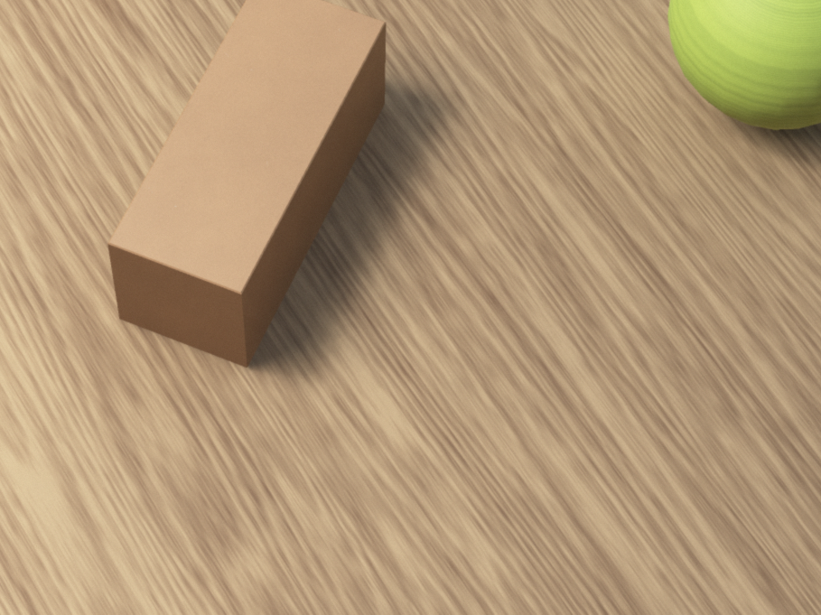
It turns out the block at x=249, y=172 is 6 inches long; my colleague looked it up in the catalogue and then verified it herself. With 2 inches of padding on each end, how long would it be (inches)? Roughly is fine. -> 10 inches
